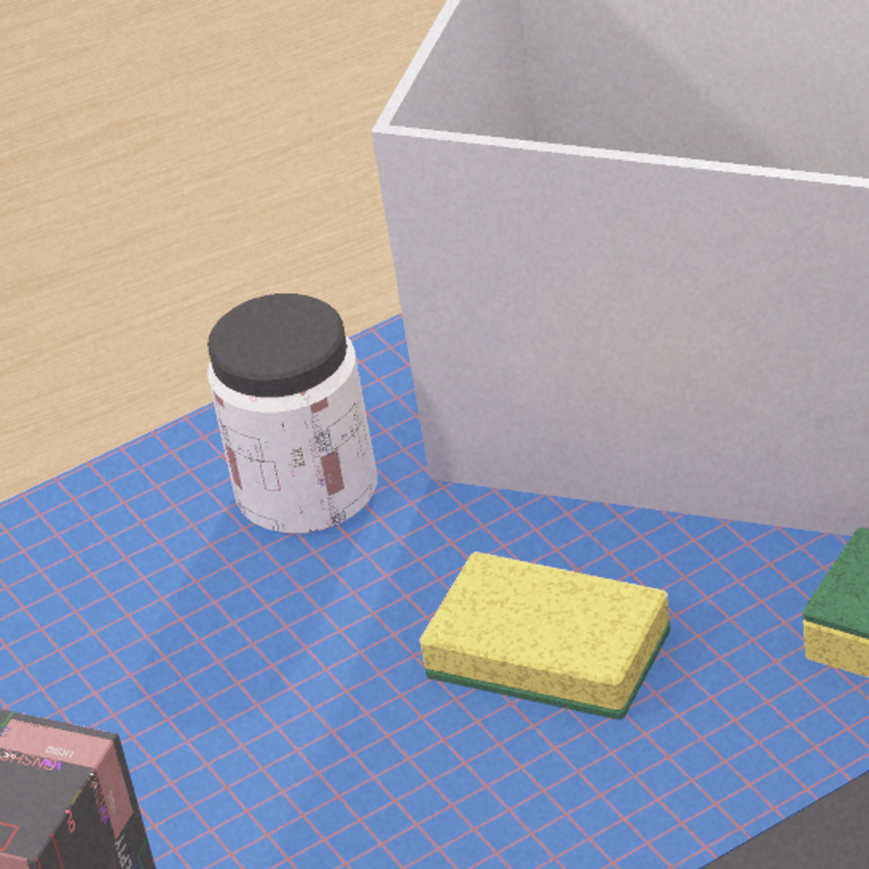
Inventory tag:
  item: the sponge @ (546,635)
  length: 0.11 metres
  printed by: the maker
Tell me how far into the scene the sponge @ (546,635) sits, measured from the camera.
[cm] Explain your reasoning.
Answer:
True span = 11.0 cm (given)
Edges: (437, 611), (654, 658)
Span in pixels = √((654 - 437)² + (658 - 611)²) = 222 px
Focal length ≈ 3250 px
Depth = focal length × true span / span in pixels = 3250 × 11.0 / 222 = 161.0 cm
